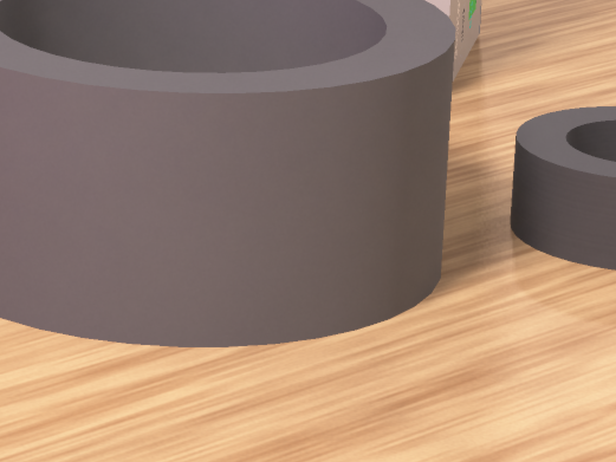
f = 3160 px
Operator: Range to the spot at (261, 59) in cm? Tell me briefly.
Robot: Around 64.6cm.
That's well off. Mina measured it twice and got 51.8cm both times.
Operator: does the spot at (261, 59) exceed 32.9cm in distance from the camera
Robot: Yes
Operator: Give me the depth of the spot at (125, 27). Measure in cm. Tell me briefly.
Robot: The depth is 51.6cm.
